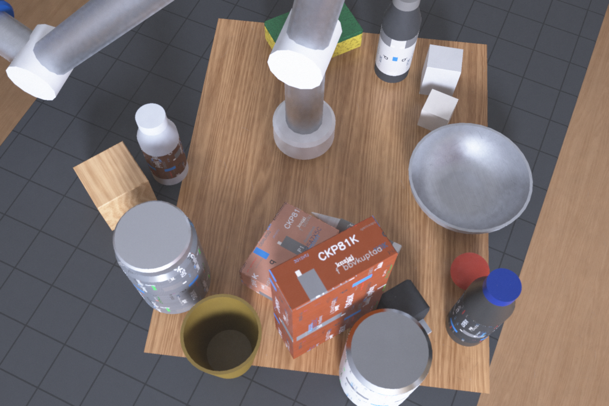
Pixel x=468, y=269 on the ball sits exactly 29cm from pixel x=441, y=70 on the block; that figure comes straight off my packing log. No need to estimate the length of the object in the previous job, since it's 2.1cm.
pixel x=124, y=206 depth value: 83cm
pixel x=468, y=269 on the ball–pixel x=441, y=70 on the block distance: 29cm
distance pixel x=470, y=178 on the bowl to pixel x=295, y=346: 35.1cm
